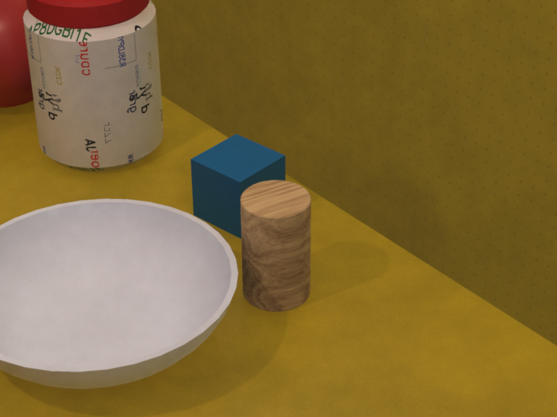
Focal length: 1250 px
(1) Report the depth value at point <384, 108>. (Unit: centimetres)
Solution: 105.3 centimetres
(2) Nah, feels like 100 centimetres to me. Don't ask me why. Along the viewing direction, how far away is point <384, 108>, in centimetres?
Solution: 105.3 centimetres
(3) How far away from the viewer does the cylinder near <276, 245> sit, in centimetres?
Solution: 56.7 centimetres
